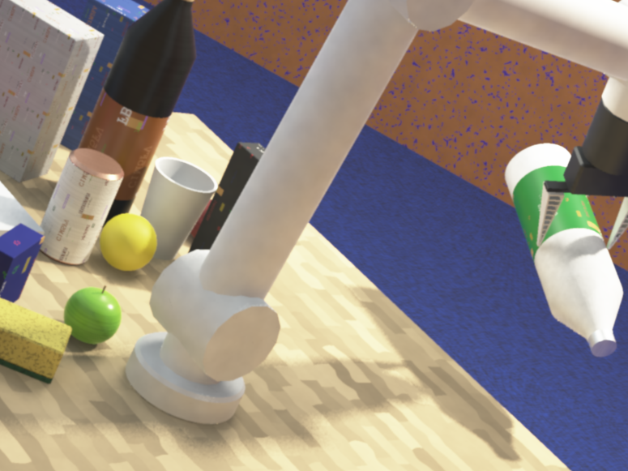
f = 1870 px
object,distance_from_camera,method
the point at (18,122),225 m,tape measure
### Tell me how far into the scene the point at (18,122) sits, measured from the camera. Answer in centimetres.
I think there's been a mix-up: it looks like 225 centimetres, not 225 m.

